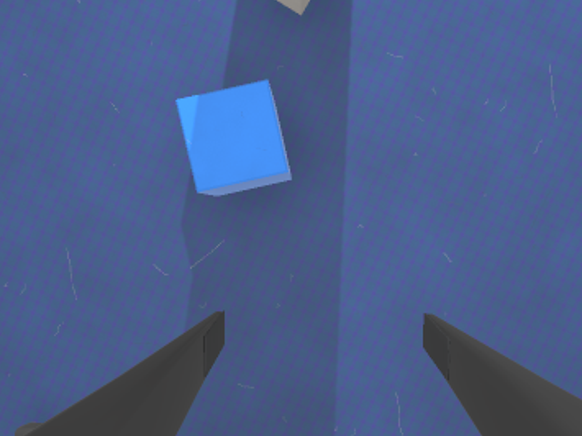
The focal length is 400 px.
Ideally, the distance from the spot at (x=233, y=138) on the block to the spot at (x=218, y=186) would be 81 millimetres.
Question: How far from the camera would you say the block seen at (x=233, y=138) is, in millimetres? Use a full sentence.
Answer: The camera is separated from the block seen at (x=233, y=138) by 232 millimetres.

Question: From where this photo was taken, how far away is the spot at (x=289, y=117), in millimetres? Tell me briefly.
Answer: The camera depth at the spot at (x=289, y=117) is 284 millimetres.

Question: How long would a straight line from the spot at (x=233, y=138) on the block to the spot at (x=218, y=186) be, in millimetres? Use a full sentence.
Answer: Measured in 3D, the distance from the spot at (x=233, y=138) on the block to the spot at (x=218, y=186) is 28 millimetres.

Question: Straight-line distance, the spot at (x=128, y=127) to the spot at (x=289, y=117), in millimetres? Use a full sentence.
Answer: The spot at (x=128, y=127) and the spot at (x=289, y=117) are 113 millimetres apart.

